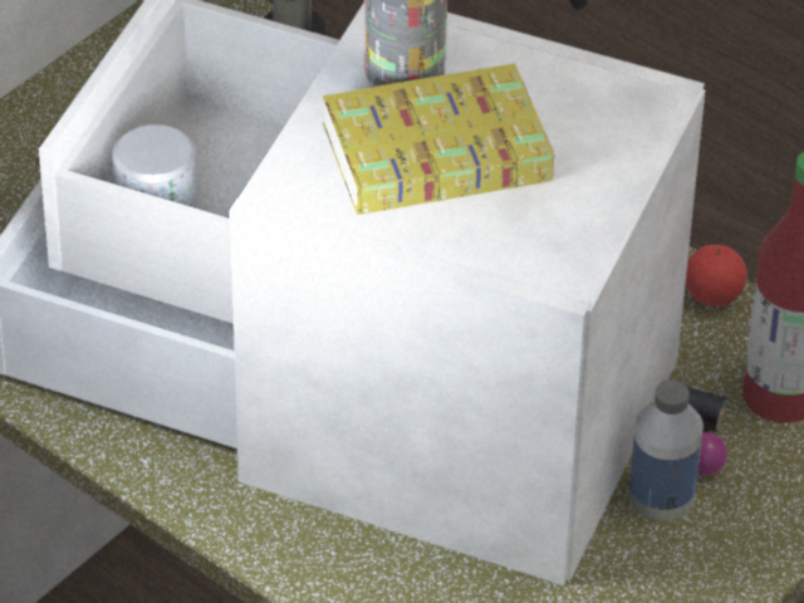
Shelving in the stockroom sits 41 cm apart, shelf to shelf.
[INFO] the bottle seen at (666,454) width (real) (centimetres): 6
